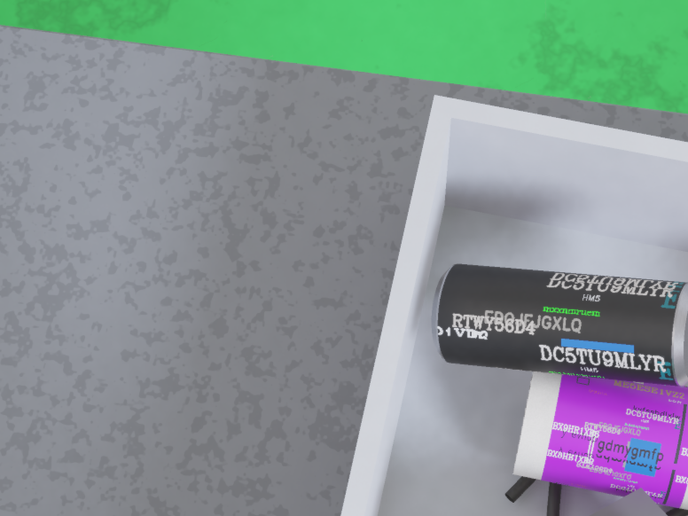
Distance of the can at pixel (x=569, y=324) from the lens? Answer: The depth of the can at pixel (x=569, y=324) is 1058 mm.
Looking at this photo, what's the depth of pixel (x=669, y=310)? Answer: Measured from the camera, pixel (x=669, y=310) is 1041 mm away.
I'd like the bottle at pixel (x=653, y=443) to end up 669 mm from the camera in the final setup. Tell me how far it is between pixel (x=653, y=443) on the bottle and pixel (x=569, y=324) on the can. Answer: A string stretched from pixel (x=653, y=443) on the bottle to pixel (x=569, y=324) on the can would measure 81 mm.
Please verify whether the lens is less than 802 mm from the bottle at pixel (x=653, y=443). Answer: nope
